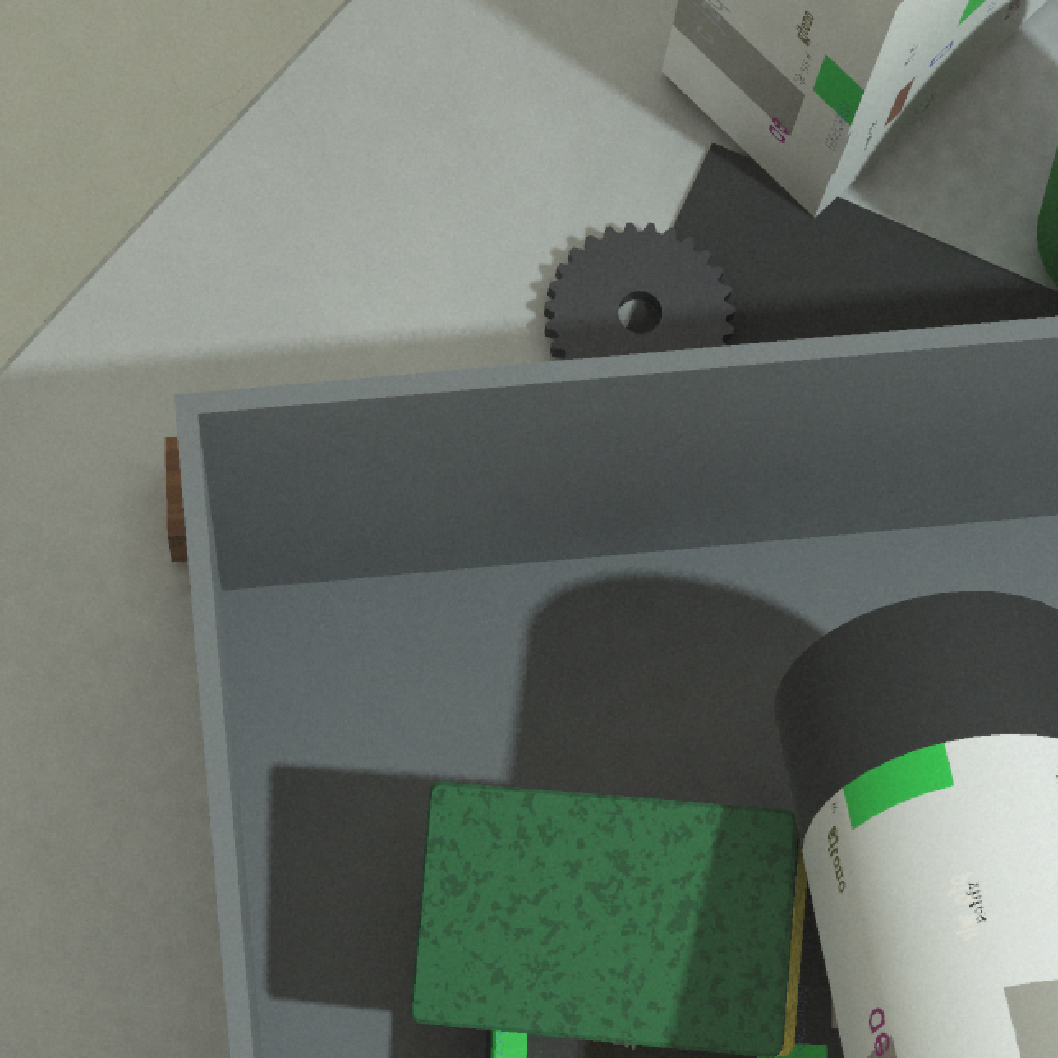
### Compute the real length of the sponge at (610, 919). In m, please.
0.091

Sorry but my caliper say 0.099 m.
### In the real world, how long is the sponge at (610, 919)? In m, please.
0.099

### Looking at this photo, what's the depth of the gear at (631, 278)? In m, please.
1.03

